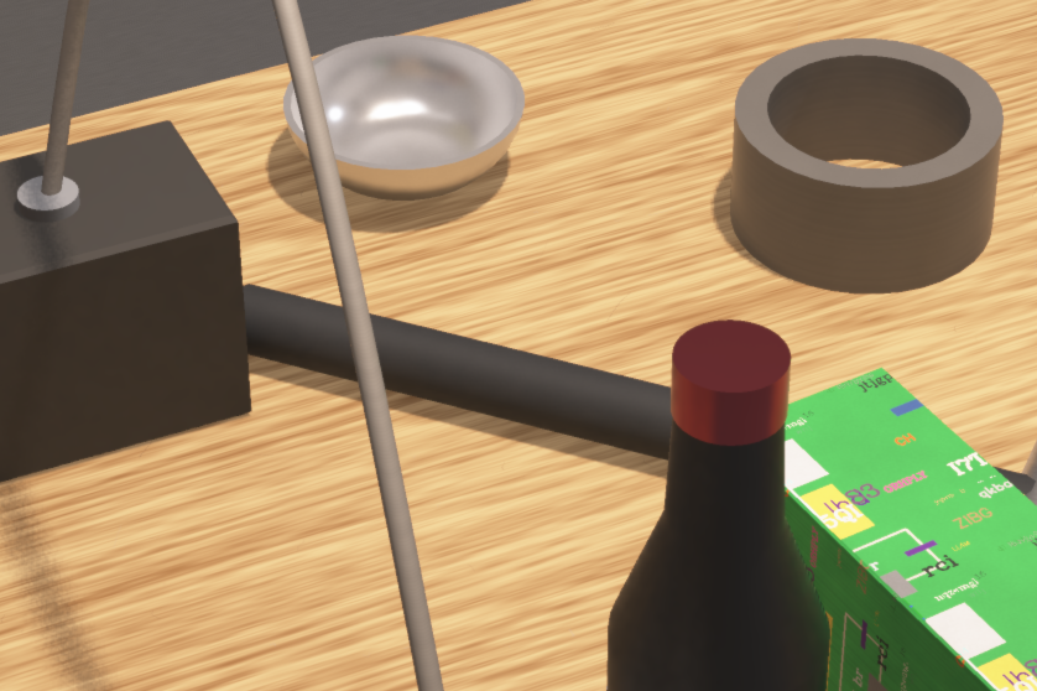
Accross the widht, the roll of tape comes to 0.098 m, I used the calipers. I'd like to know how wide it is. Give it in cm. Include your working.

True size = 9.8 cm (given)
So the width is 9.8 cm.
